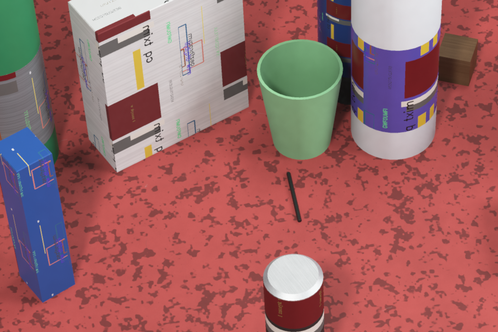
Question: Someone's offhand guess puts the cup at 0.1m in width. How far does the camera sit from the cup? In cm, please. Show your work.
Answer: Actual size: about 7.7 cm
Edge pixels: (261, 92), (336, 105)
Size in pixels = sqrt((336 - 261)^2 + (105 - 92)^2) = 76 px
Focal length: about 1830 px
Distance from the camera = focal length * actual size / size in pixels = 1830 * 7.7 / 76 = 185.4 cm
